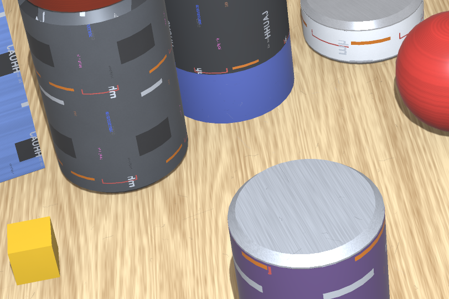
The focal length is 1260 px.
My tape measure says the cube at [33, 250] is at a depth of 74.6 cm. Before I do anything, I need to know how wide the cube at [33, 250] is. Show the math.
Distance from the camera = 74.6 cm, as given
Endpoints: (8, 255), (57, 246)
Size in pixels = √((57 - 8)² + (255 - 246)²) = 50 px
True size = distance from the camera × size in pixels / focal length = 74.6 × 50 / 1260 = 3.0 cm
